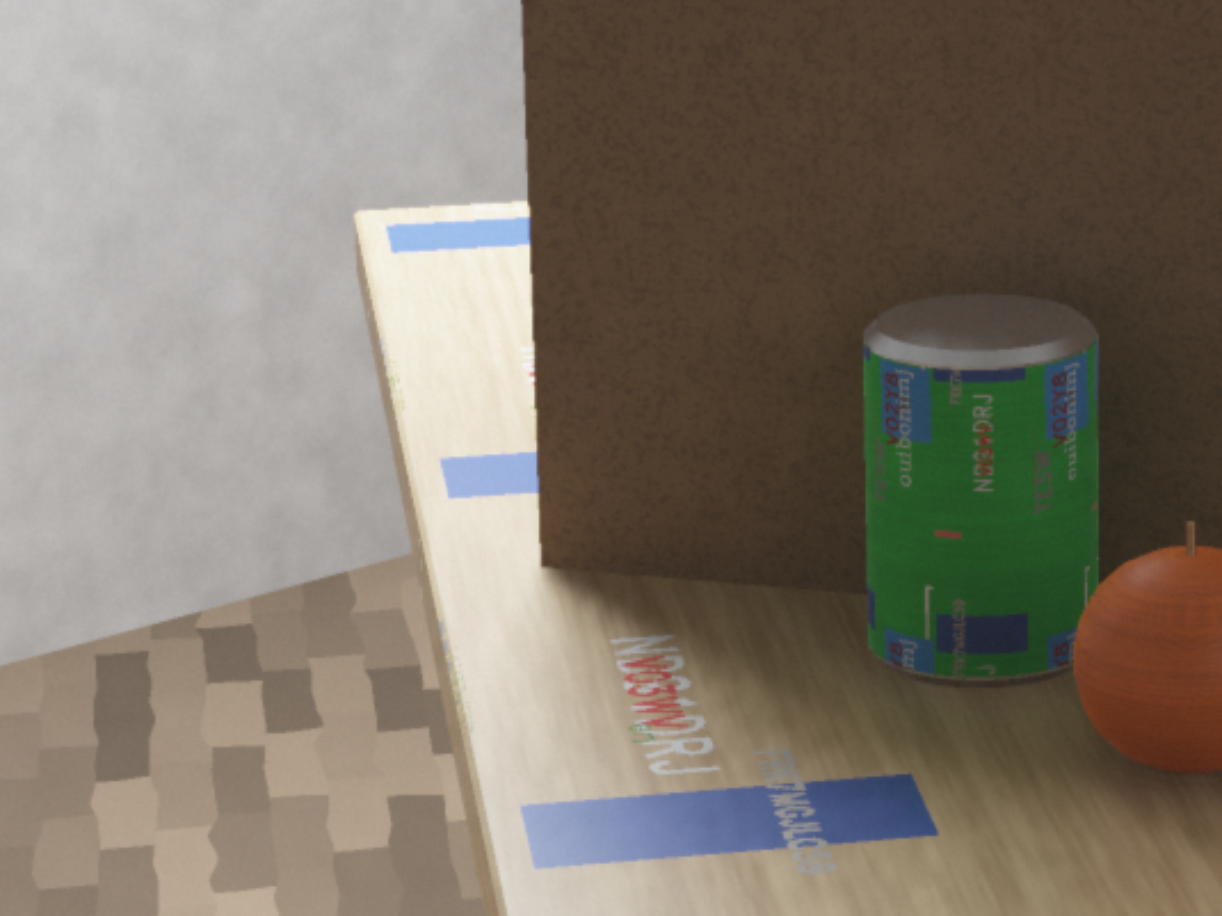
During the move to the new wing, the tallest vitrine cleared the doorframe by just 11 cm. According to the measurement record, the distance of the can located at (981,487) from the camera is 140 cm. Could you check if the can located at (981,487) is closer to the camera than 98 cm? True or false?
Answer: False
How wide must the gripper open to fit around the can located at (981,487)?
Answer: 7 cm
